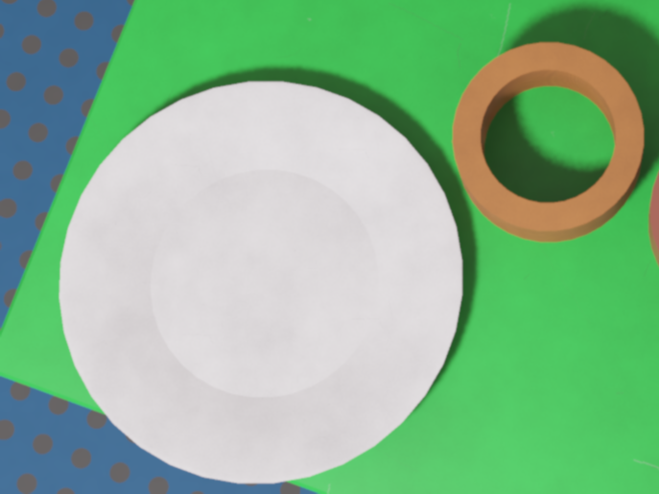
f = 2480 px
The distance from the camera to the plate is 1.4 m.
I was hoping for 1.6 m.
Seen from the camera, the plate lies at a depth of 1.4 m.
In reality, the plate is 0.2 m wide.
